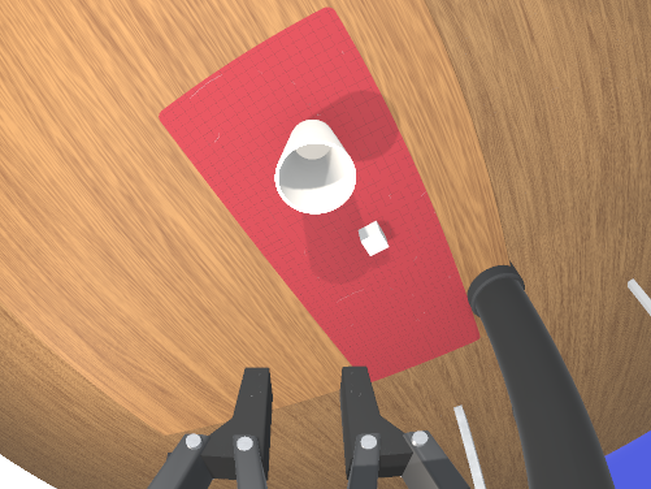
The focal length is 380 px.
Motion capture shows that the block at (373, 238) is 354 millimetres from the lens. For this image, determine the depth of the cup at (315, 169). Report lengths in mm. about 311 millimetres
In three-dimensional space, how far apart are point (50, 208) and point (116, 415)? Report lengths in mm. about 1615 millimetres
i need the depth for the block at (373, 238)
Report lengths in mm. 354 millimetres
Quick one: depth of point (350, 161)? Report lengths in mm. about 245 millimetres
